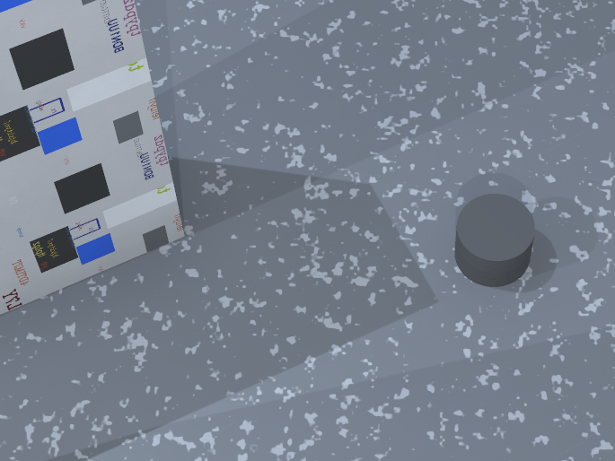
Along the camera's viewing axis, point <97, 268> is 78.2 cm out.
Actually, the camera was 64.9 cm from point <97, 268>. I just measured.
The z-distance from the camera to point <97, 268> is 64.9 cm.
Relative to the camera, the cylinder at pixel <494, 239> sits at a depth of 62.9 cm.
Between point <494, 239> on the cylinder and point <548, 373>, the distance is 5.6 cm.
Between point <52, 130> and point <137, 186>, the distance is 6 cm.
